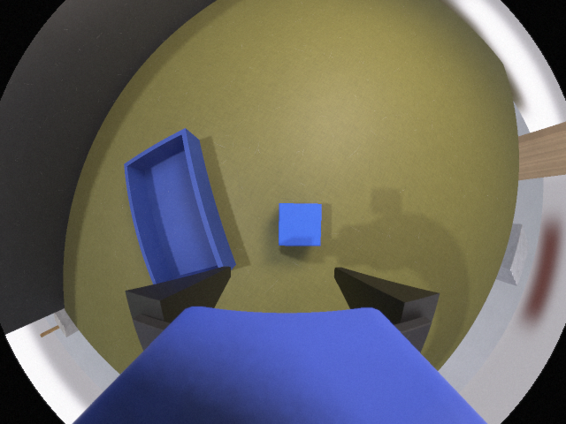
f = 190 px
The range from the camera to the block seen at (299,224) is 19.4 cm.
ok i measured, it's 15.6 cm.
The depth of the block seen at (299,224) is 15.6 cm.
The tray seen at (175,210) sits 19 cm from the camera.
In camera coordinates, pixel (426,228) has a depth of 19.1 cm.
